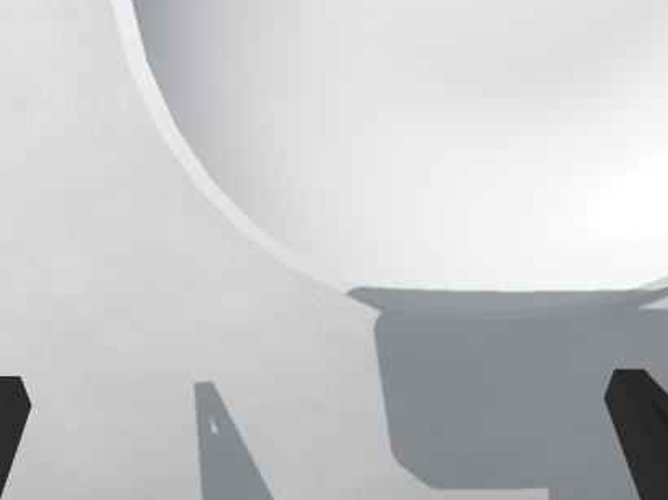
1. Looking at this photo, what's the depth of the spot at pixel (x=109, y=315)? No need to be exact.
Estimated at 19 centimeters.
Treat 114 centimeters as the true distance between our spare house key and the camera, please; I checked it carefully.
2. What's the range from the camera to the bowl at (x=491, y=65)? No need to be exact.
It's about 15 centimeters away.
